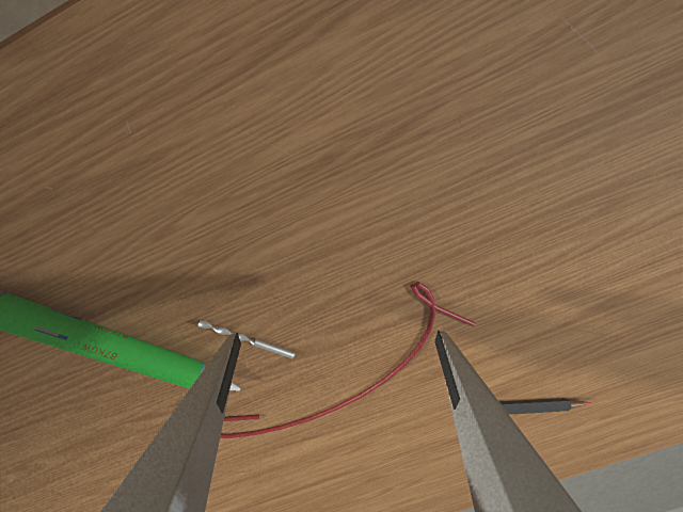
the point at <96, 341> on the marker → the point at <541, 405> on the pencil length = 11.9 in
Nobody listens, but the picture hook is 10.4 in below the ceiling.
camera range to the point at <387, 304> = 7.3 in
